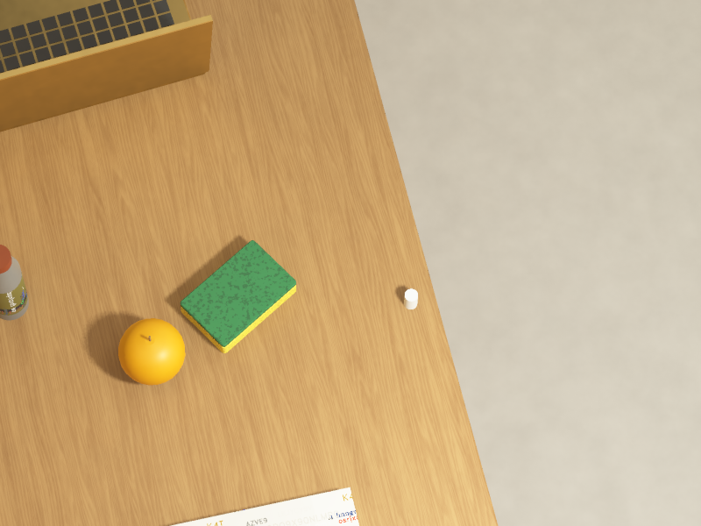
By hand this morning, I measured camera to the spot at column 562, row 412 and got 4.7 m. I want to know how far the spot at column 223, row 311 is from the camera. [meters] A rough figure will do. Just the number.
3.7
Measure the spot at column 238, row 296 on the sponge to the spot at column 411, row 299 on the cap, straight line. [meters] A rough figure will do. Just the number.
0.3
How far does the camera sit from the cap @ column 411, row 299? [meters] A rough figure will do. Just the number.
3.7
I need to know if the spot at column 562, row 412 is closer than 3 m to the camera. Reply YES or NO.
NO
